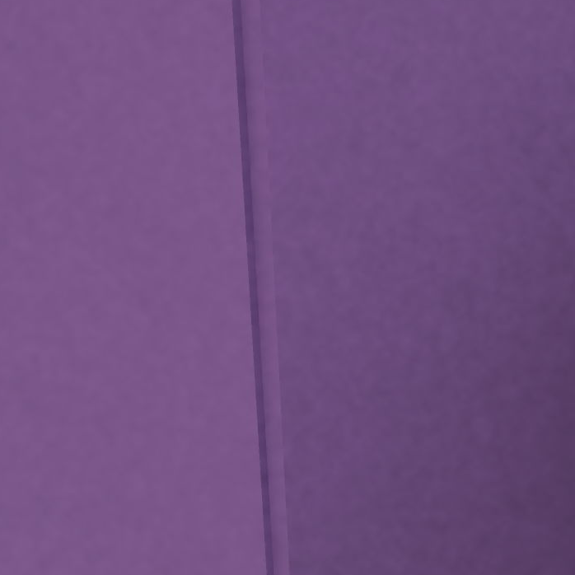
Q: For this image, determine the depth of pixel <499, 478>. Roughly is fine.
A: 0.58 metres
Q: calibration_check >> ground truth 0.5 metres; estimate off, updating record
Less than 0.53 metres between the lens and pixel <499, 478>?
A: yes
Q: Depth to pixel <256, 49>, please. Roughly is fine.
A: 0.35 metres
